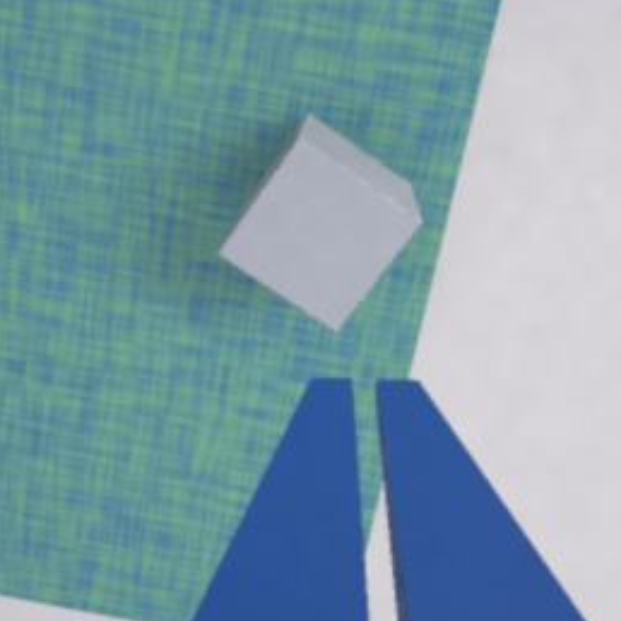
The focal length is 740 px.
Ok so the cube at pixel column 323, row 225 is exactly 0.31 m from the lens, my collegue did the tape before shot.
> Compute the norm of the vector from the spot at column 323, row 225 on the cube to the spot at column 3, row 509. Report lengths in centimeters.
28.2
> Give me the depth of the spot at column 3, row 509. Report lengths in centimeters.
46
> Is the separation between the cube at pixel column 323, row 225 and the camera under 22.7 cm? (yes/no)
No.
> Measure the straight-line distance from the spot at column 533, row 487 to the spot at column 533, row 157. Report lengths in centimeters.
19
